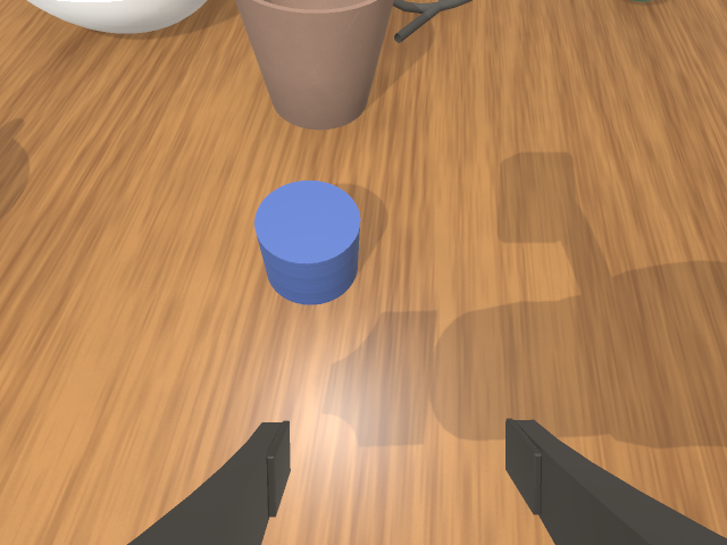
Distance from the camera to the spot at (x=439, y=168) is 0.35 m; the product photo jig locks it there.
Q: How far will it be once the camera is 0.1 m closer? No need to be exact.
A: 0.25 m.
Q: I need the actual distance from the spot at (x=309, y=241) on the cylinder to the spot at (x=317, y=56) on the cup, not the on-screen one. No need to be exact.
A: Approximately 0.13 m.
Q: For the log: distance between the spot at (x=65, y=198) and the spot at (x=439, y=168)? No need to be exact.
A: Approximately 0.27 m.
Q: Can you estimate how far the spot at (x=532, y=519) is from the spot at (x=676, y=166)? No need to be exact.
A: Approximately 0.29 m.
